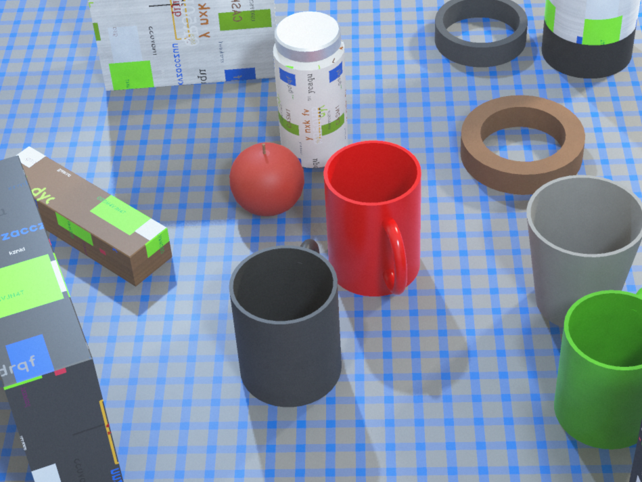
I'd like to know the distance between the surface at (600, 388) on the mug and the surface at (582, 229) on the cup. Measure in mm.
182 mm

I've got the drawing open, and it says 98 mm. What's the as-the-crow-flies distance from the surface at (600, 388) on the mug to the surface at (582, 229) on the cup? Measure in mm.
98 mm

